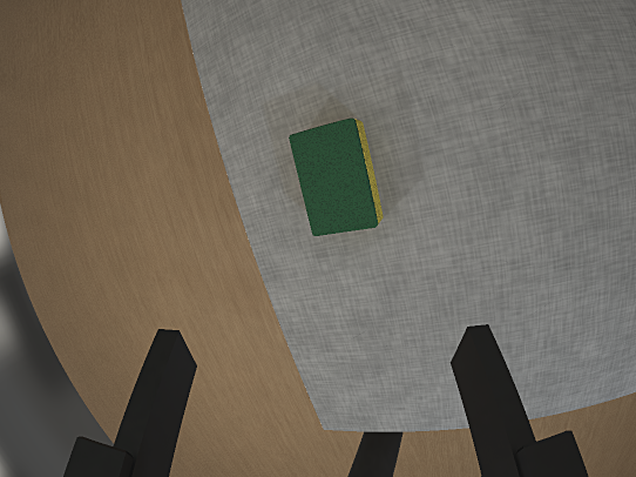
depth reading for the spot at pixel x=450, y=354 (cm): 35.3
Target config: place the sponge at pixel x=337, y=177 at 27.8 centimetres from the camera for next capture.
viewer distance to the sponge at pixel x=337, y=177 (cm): 30.5
